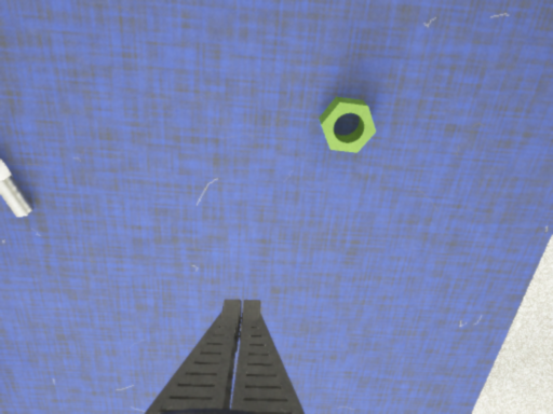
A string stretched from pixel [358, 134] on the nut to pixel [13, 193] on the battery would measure 0.197m.
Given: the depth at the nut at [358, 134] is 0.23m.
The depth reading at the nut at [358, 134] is 0.23m.
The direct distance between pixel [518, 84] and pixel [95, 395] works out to 0.365m.
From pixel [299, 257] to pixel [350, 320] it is 0.068m.
